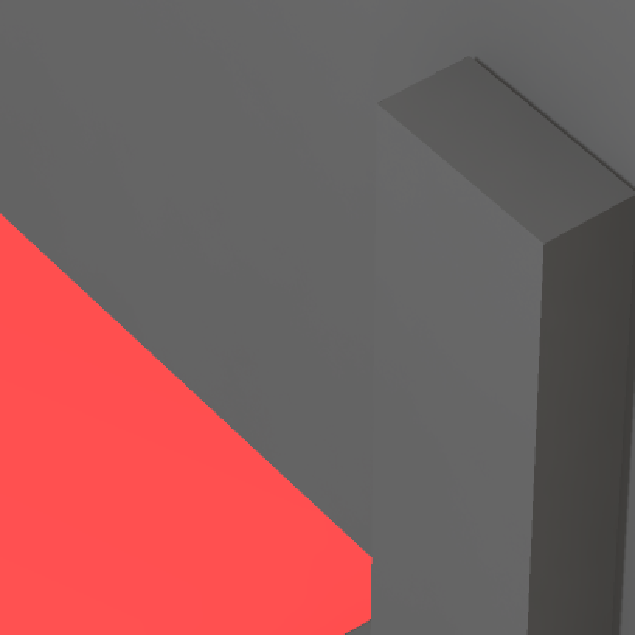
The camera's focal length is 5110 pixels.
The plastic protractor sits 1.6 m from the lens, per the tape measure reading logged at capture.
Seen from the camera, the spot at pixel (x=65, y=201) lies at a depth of 1.284 m.
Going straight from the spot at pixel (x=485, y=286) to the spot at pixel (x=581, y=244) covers 0.028 m.
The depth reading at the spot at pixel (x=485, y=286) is 1.071 m.
